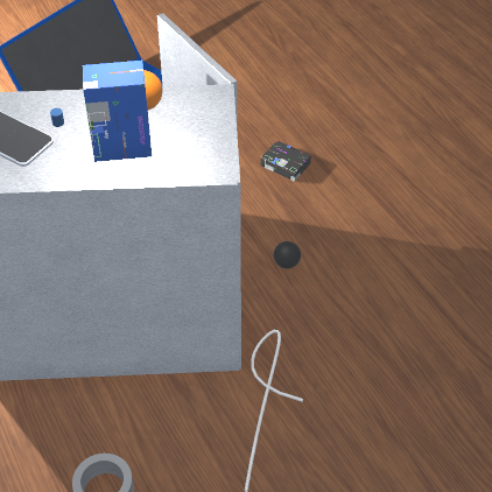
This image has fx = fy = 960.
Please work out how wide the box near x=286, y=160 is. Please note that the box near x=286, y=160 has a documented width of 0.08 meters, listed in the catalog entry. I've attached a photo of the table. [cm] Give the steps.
Physical span = 8.0 cm (your figure)
Answer: 8.0 cm
